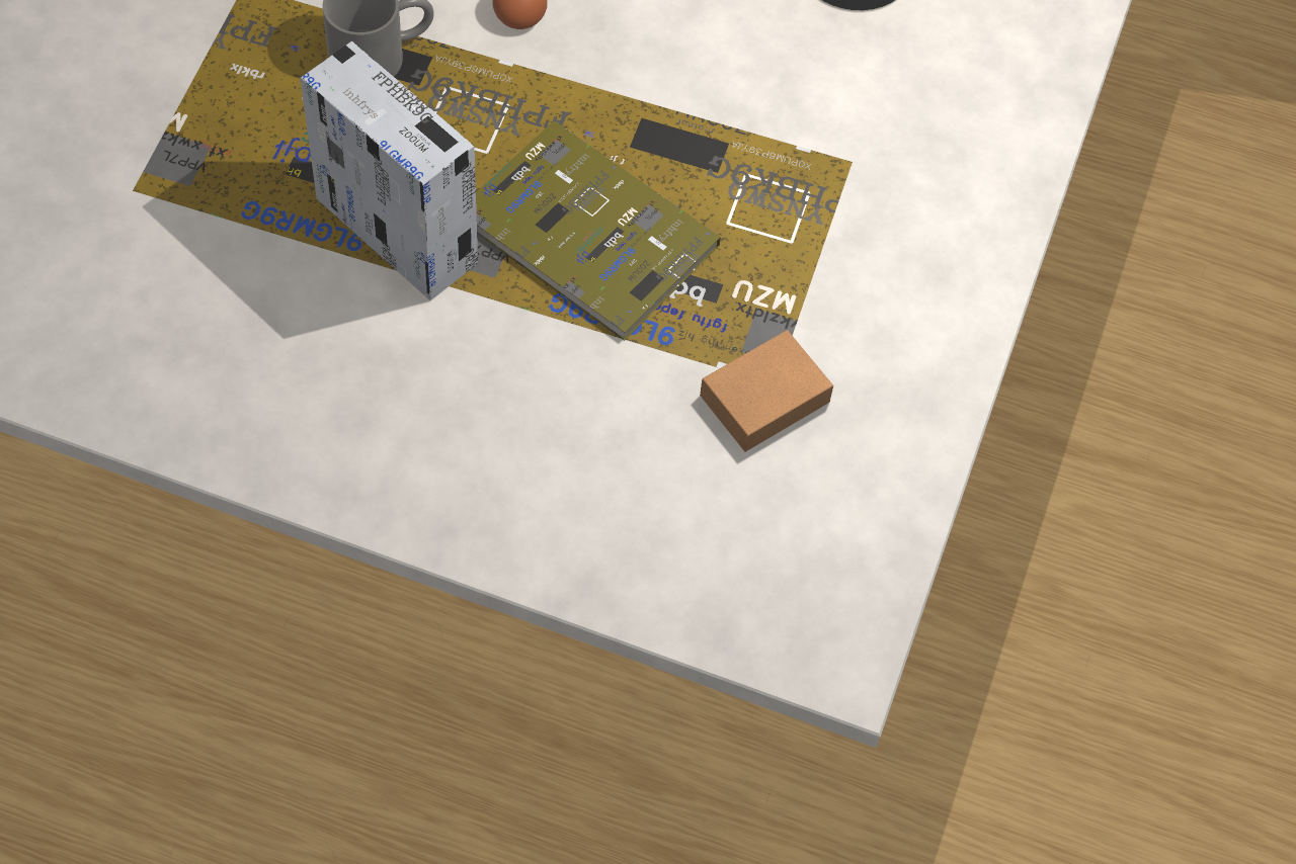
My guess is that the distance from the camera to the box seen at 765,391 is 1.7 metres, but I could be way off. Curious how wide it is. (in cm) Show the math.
Depth: about 209.9 cm
Opposite edges: (718, 418), (813, 362)
Size in pixels = sqrt((813 - 718)^2 + (418 - 362)^2) = 110 px
Focal length: about 2250 px
Real size = depth * size in pixels / focal length = 209.9 * 110 / 2250 = 10.3 cm
